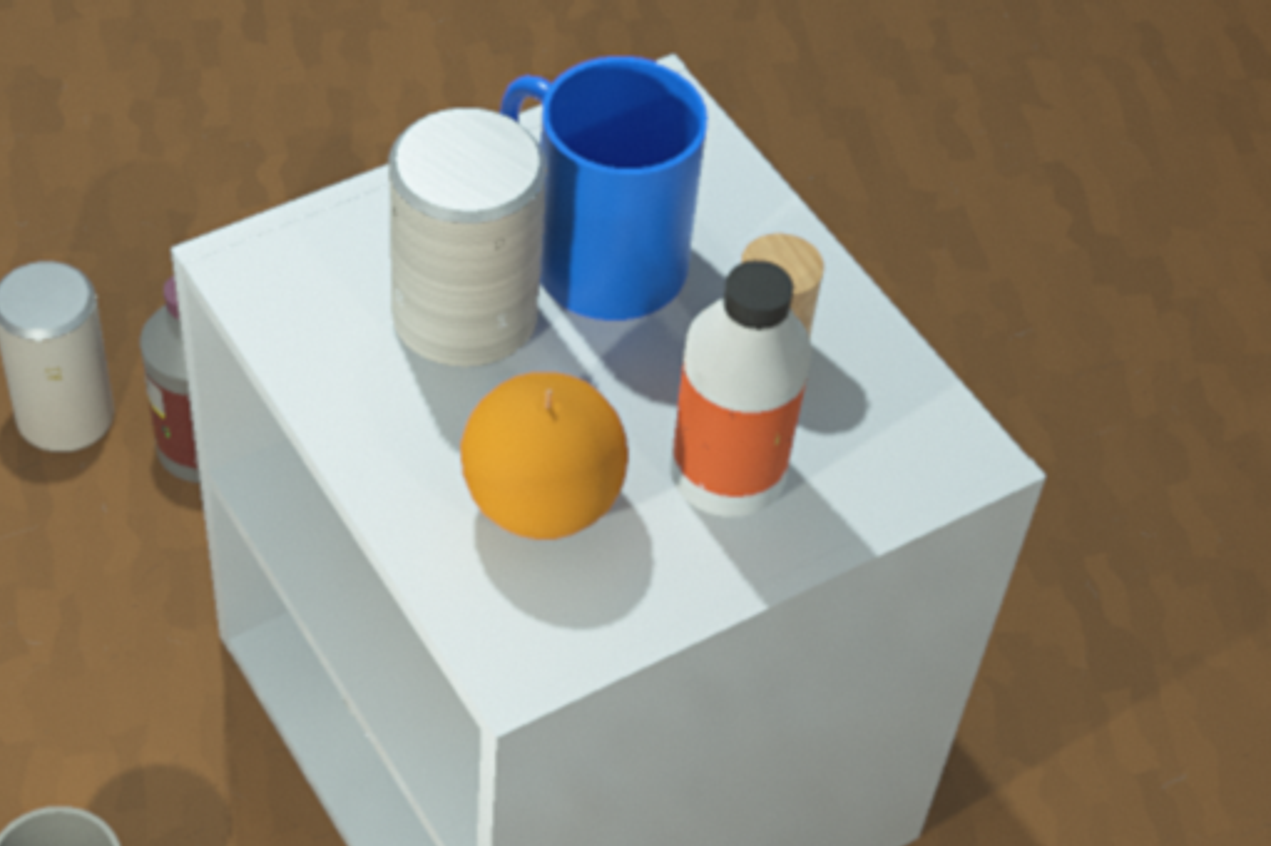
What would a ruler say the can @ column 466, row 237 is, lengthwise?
Around 12.5 centimetres long.

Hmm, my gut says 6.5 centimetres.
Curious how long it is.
About 12.5 centimetres.

